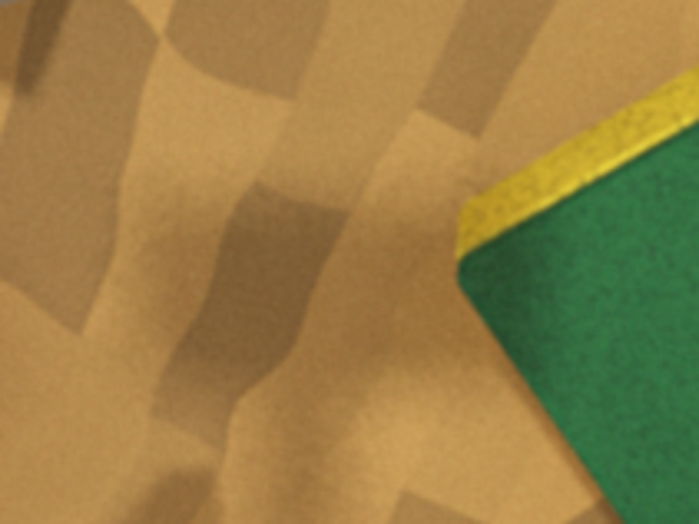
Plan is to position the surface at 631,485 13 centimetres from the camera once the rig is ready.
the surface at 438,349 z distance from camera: 18.5 centimetres.
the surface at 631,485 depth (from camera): 15.5 centimetres.
